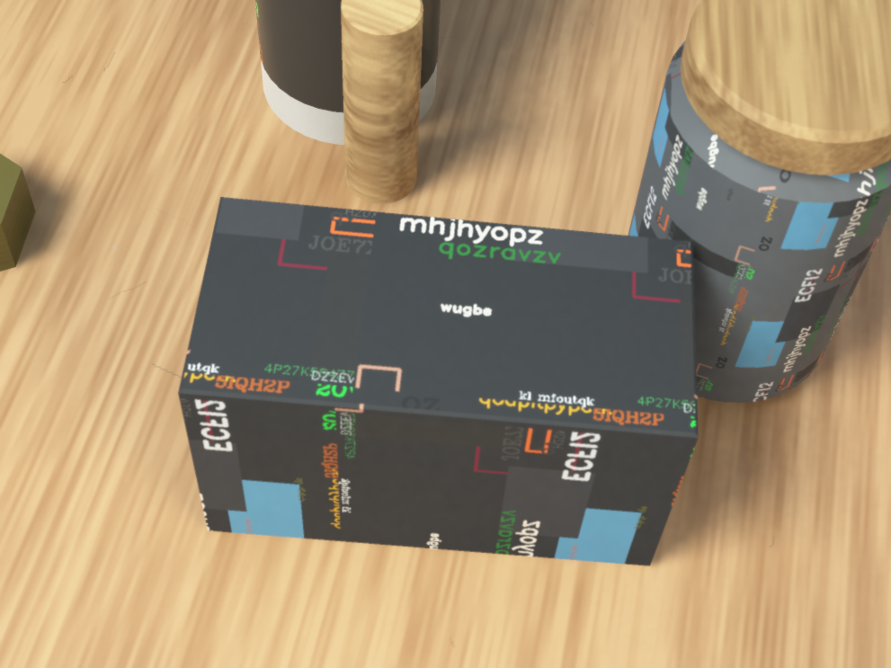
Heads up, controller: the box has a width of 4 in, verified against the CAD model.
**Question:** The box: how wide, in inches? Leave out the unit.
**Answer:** 4

